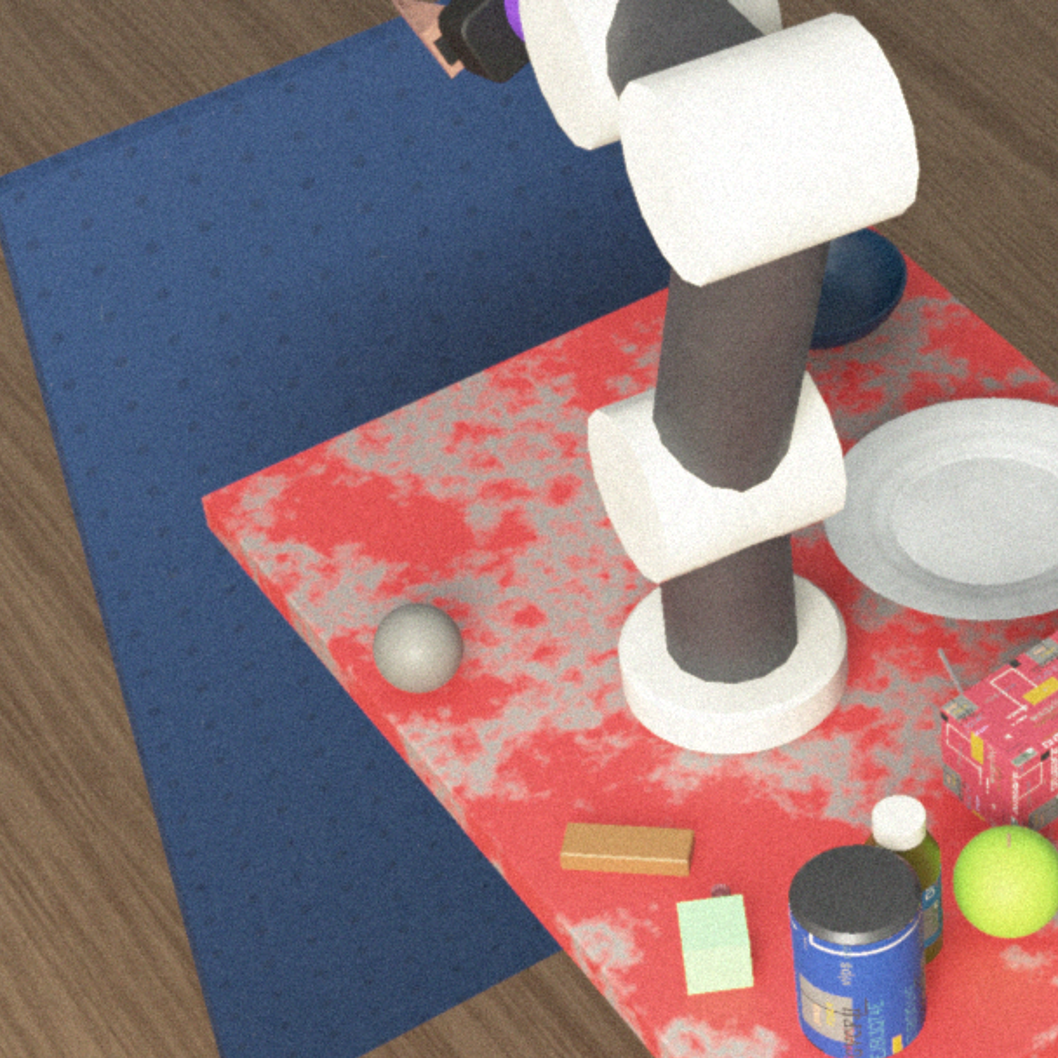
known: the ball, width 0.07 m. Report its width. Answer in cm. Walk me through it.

Real size = 7.0 cm (your figure)
There's nothing to calculate: the width is 7.0 cm.
